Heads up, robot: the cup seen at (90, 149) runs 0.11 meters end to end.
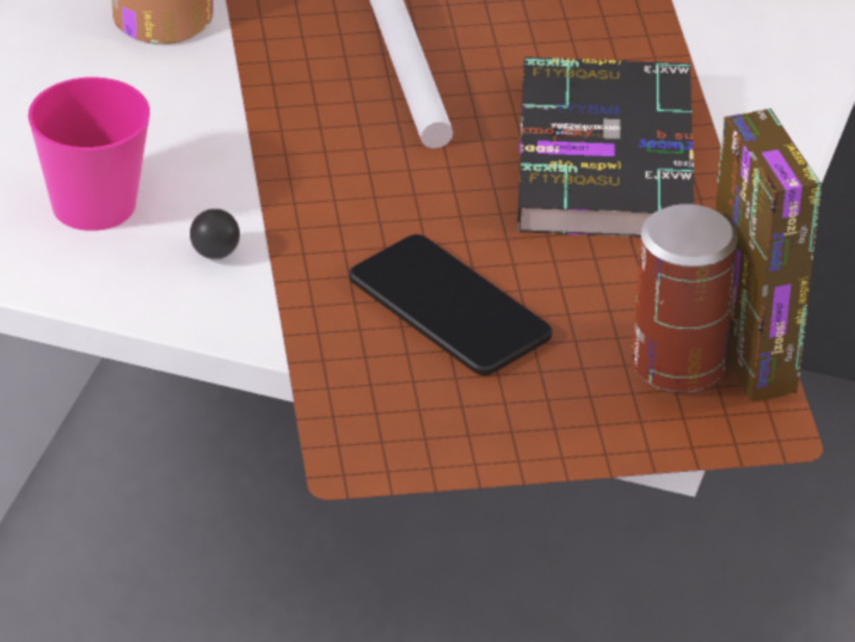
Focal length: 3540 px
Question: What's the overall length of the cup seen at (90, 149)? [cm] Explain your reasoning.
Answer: Real span = 11.0 cm (from the question)
There's nothing to calculate: the length is 11.0 cm.
